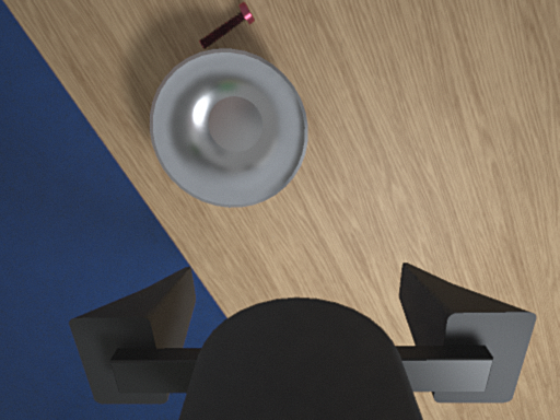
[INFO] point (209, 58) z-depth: 32.2 centimetres
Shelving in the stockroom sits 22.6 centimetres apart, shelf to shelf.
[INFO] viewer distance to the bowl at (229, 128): 38.3 centimetres
